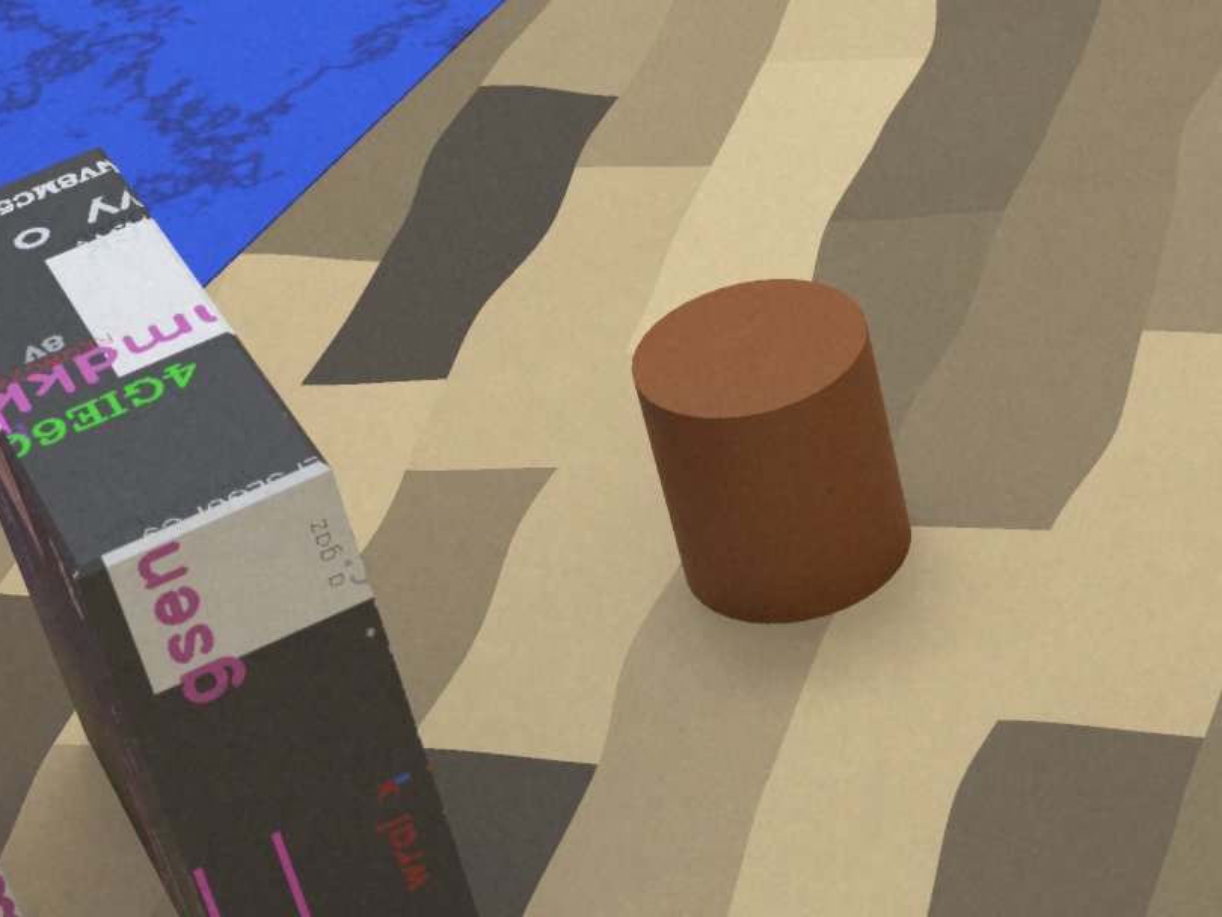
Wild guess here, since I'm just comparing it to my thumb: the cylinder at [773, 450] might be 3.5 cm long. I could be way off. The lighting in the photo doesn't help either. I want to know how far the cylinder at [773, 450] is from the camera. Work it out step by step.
Physical span ≈ 4.0 cm
Endpoints: (733, 285), (816, 617)
Span in the image = √((816 − 733)² + (617 − 285)²) = 342 px
Focal length ≈ 3390 px
Distance from the camera = focal length × physical span / span in the image = 3390 × 4.0 / 342 = 39.6 cm
